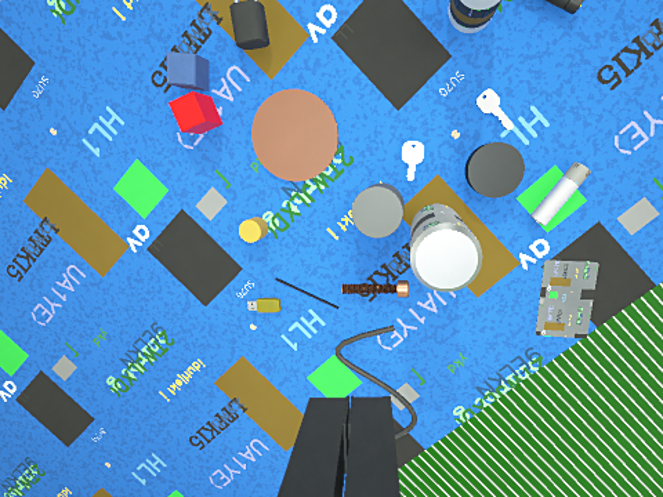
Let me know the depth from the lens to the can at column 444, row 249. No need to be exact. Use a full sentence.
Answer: The distance from the camera to the can at column 444, row 249 is 28 centimetres.
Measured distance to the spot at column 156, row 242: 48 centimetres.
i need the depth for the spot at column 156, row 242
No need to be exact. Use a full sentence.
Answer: The distance from the camera to the spot at column 156, row 242 is 48 centimetres.
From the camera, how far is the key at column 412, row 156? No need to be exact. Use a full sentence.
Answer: The camera is separated from the key at column 412, row 156 by 39 centimetres.
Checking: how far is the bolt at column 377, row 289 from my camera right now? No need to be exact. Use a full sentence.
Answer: The depth of the bolt at column 377, row 289 is 42 centimetres.
